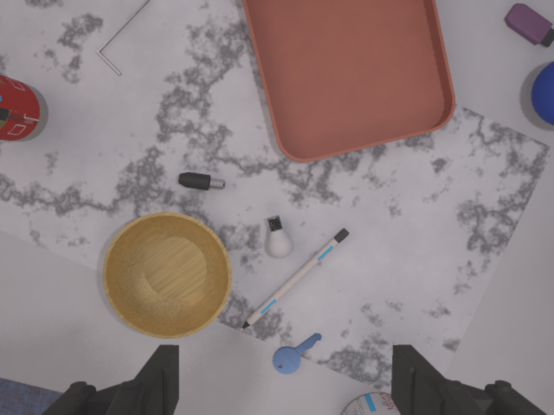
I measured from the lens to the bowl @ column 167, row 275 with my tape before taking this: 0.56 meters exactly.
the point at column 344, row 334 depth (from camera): 0.57 meters
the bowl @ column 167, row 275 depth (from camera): 0.56 meters
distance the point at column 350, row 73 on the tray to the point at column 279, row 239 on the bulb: 0.21 meters
